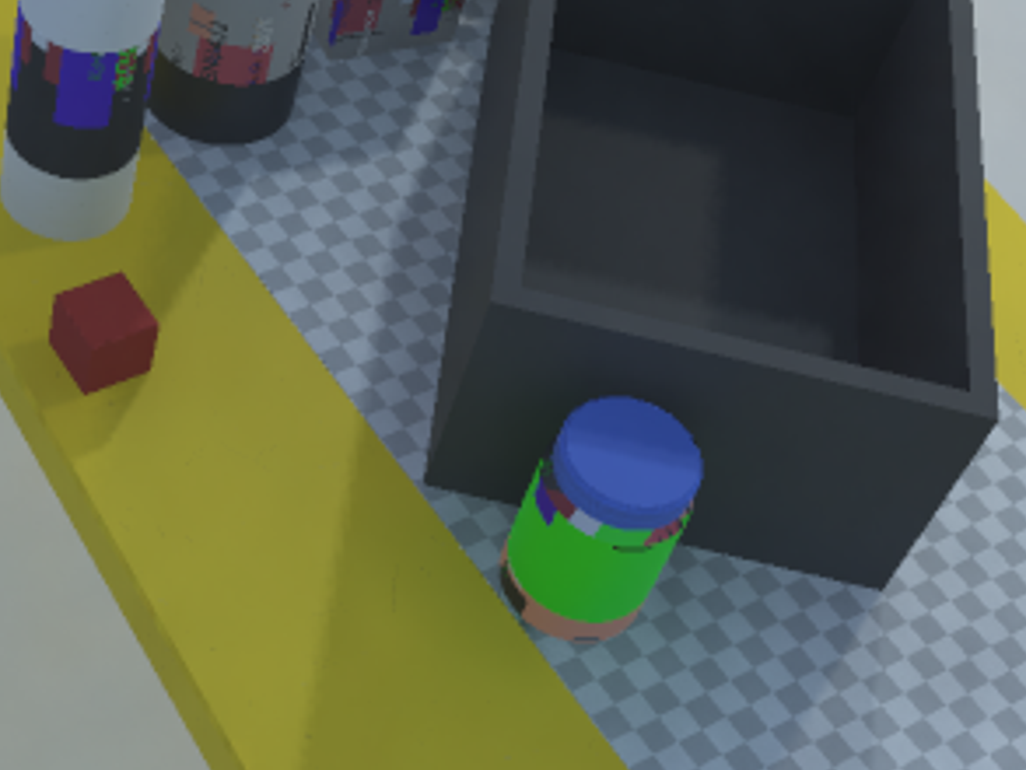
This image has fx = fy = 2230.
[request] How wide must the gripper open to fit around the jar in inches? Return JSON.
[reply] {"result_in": 2.2}
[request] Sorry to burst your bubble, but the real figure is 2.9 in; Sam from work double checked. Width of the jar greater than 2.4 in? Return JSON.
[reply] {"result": true}
